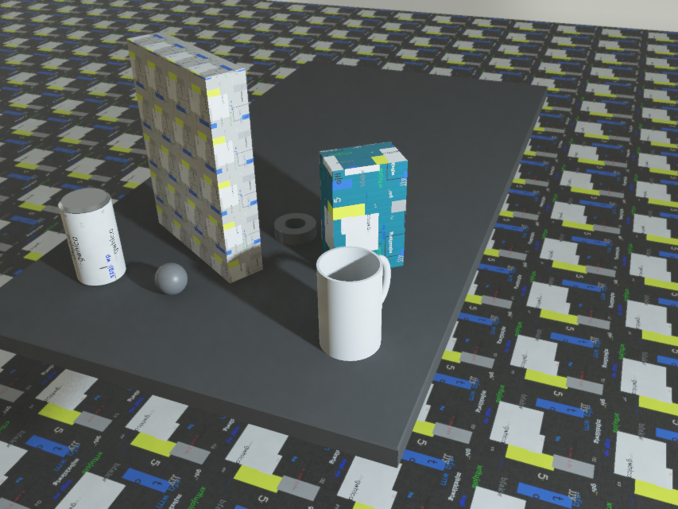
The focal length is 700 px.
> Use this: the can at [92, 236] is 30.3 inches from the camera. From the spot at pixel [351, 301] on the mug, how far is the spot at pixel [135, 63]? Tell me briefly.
15.4 inches
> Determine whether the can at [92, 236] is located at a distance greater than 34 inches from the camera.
No.
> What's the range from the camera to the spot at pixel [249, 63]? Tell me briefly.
The camera is 140.1 inches from the spot at pixel [249, 63].
